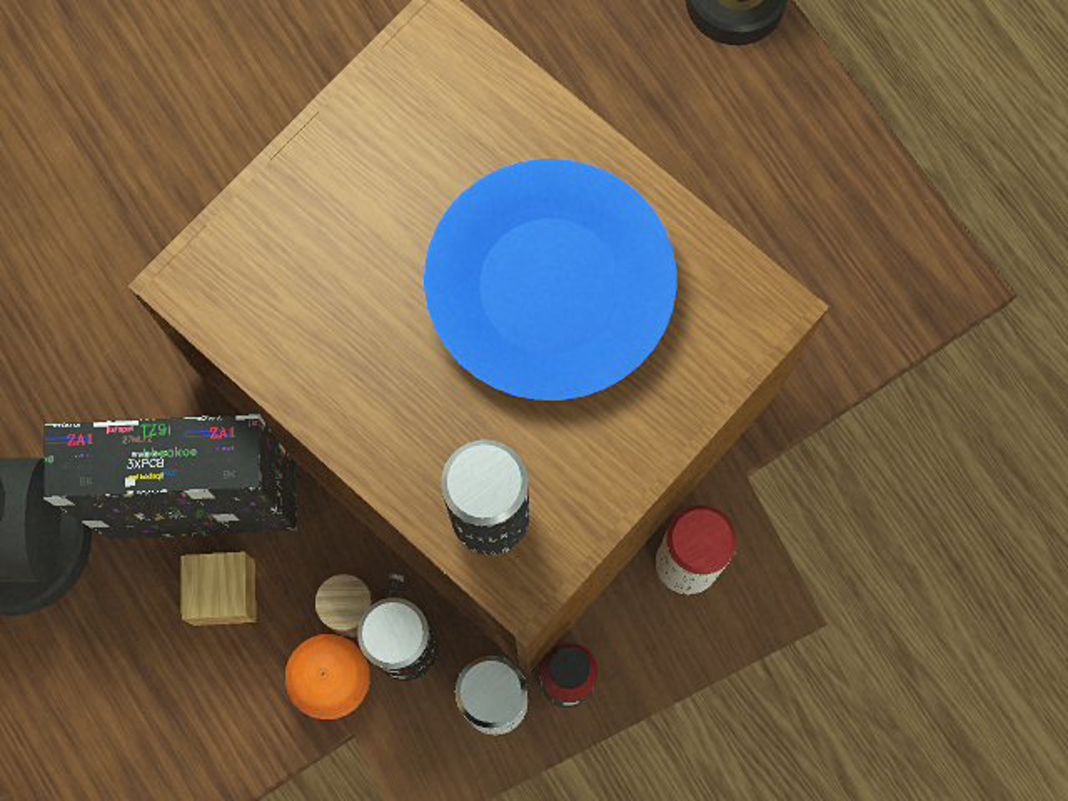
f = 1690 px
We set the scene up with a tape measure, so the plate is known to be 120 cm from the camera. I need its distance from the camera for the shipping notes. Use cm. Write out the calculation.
Depth = 120.0 cm (your figure)
No estimate is needed, so the answer is 120.0 cm.
